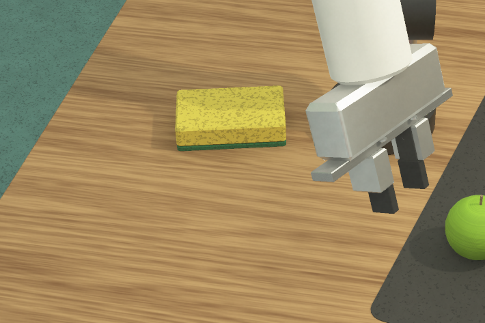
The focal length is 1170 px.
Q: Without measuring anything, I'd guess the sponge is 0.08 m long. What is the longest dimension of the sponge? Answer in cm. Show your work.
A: Distance from the camera ≈ 122.3 cm
Edges: (176, 120), (284, 115)
Size in pixels = √((284 - 176)² + (120 - 115)²) = 108 px
Physical size = distance from the camera × size in pixels / focal length = 122.3 × 108 / 1170 = 11.3 cm
